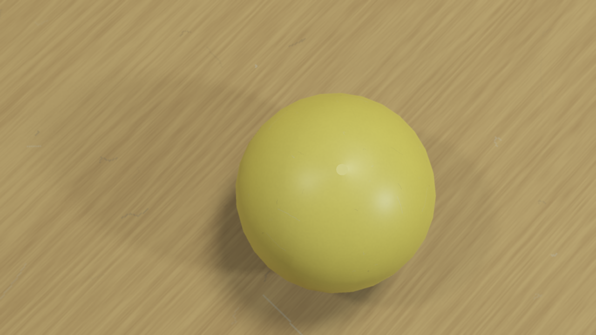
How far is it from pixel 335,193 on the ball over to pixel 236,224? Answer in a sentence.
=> A straight line from pixel 335,193 on the ball to pixel 236,224 would be 0.074 metres long.
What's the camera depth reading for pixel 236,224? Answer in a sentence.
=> The distance between the lens and pixel 236,224 is 0.307 metres.
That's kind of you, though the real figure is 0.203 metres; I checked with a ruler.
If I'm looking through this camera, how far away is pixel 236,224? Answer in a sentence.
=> Seen from the camera, pixel 236,224 lies at a depth of 0.203 metres.
